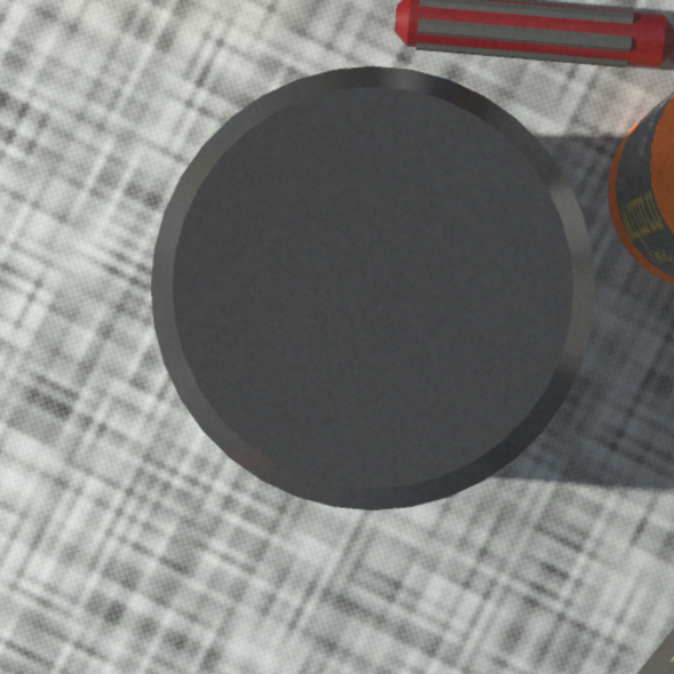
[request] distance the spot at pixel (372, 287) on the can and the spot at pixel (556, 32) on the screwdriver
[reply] Approximately 12cm
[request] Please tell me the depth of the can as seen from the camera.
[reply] Approximately 31cm
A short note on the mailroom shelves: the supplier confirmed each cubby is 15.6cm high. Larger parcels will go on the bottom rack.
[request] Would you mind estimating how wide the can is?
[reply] Approximately 7.3cm
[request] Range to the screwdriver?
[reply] Approximately 40.7cm
